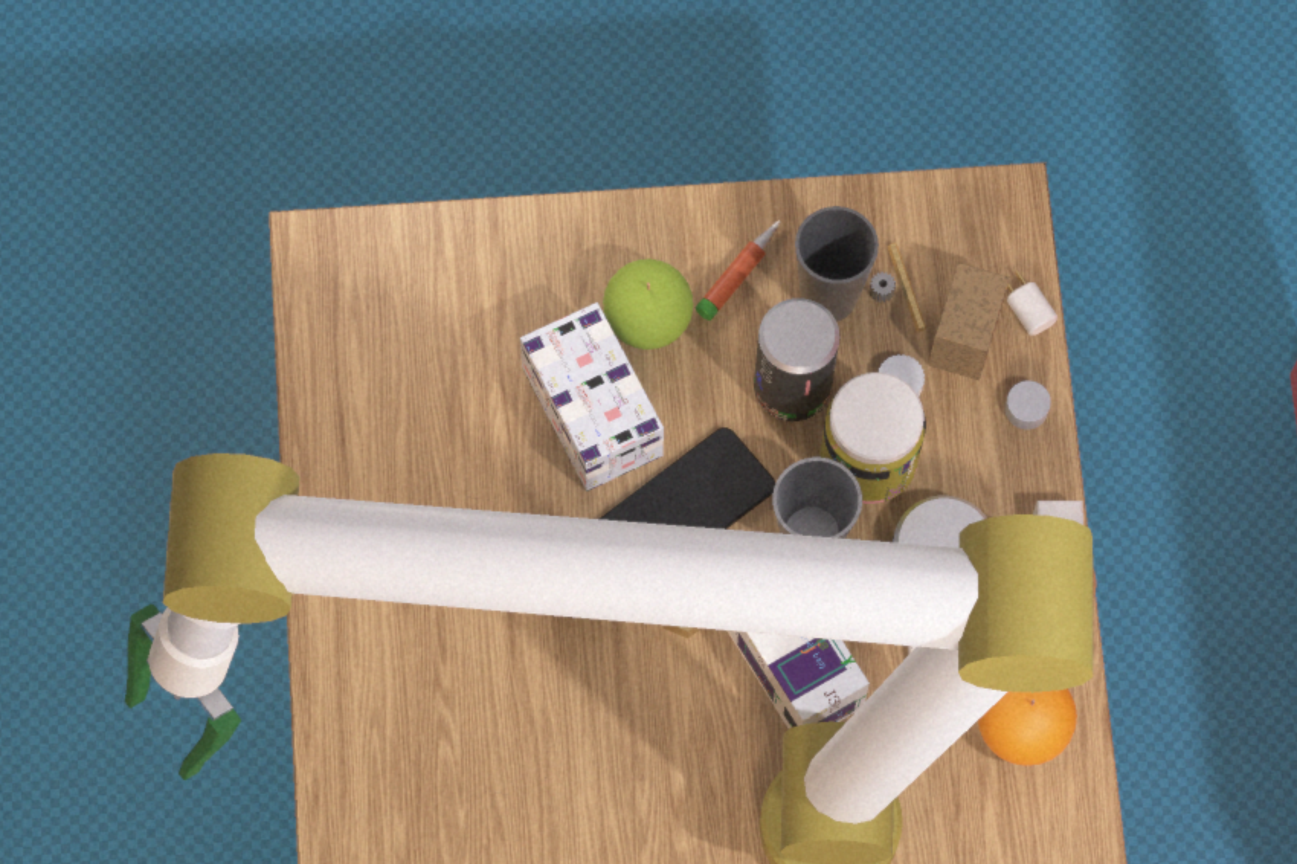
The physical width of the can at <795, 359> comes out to 0.06 meters.
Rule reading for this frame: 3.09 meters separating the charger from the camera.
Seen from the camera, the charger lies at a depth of 3.09 meters.
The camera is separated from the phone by 3.05 meters.
